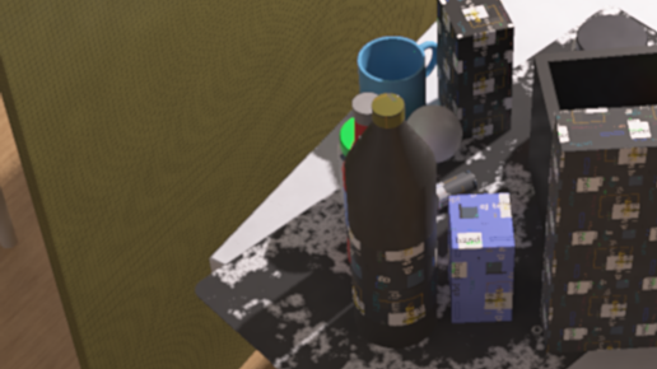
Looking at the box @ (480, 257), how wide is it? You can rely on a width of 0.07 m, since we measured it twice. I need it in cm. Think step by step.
True span = 7.0 cm (your figure)
No estimate is needed, so the answer is 7.0 cm.
